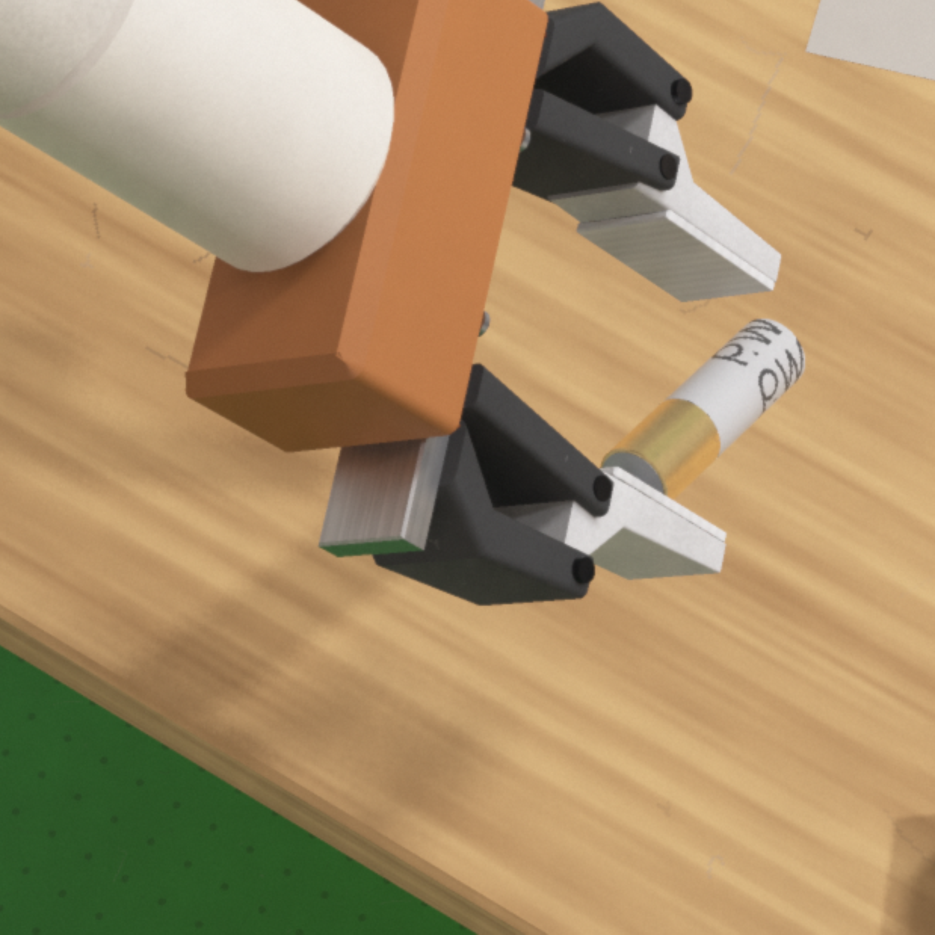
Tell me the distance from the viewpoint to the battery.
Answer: 29.5 inches
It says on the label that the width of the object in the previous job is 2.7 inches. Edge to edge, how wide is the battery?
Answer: 0.5 inches
